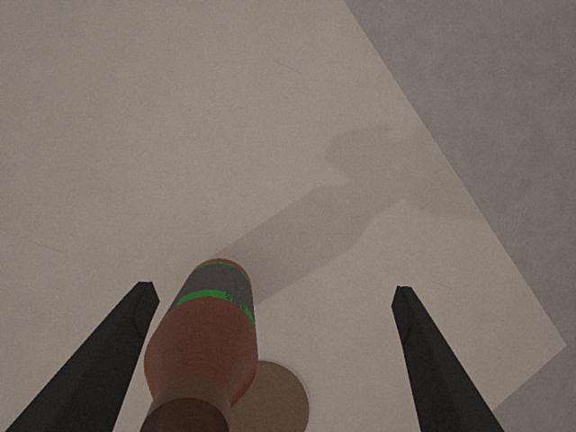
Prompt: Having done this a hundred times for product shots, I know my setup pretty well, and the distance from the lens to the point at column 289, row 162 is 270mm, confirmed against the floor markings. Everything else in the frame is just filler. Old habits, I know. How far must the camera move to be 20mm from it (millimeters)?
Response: It works out to 250mm.

